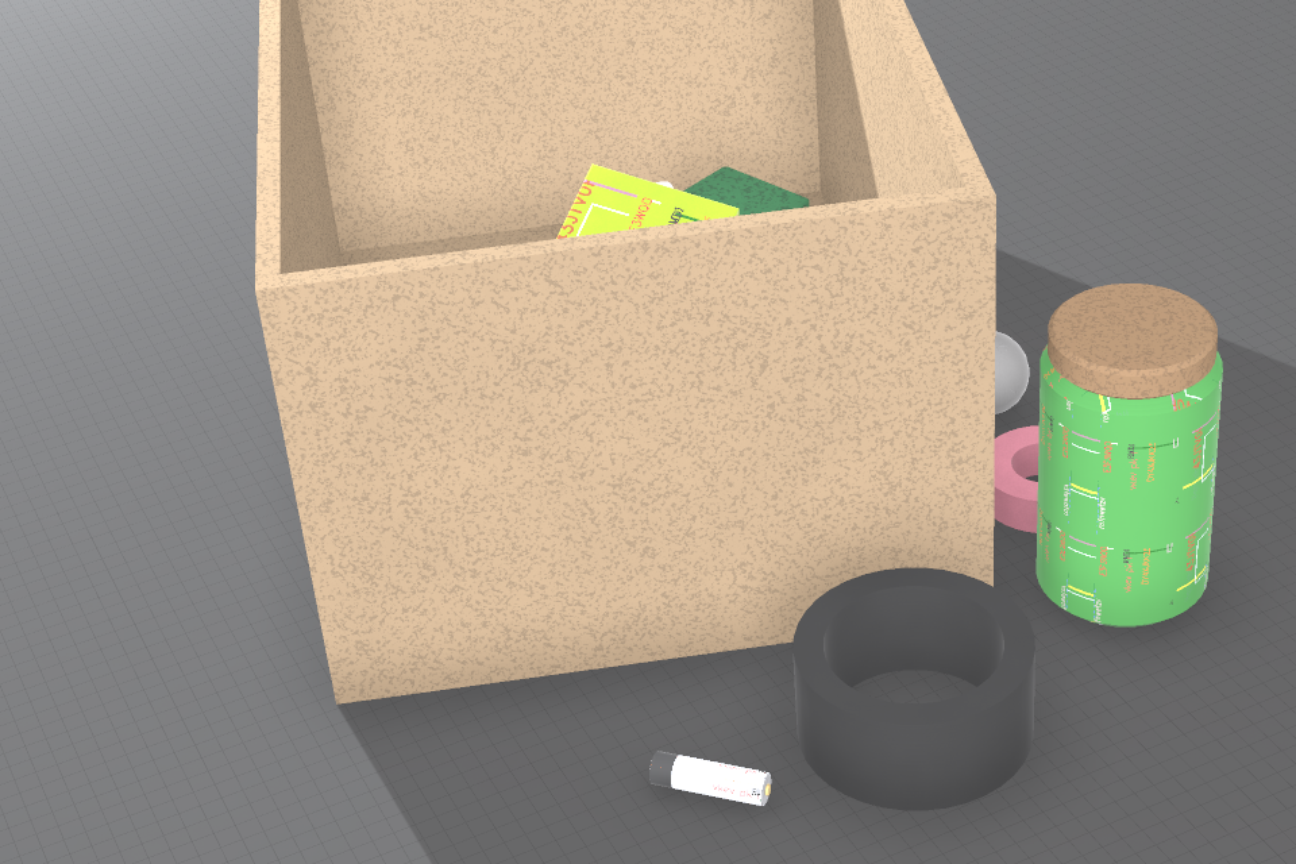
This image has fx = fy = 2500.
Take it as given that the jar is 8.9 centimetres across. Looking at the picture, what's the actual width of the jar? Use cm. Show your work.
Actual size ≈ 8.9 cm (given)
Answer: 8.9 cm
